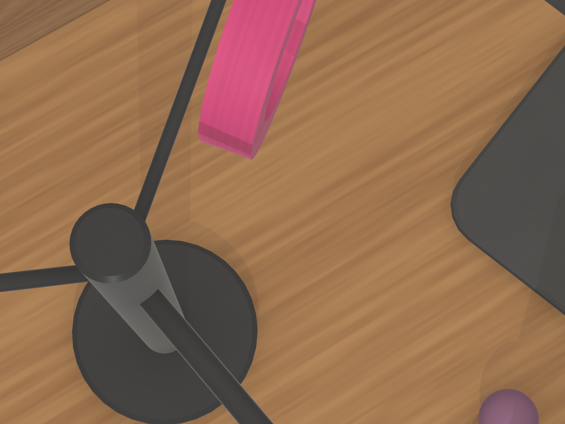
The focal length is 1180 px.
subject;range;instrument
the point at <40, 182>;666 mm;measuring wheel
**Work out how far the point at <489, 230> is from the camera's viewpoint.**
661 mm

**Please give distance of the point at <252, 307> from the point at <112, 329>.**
76 mm

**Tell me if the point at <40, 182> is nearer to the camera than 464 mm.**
no

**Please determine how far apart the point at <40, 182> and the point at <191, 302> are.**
111 mm

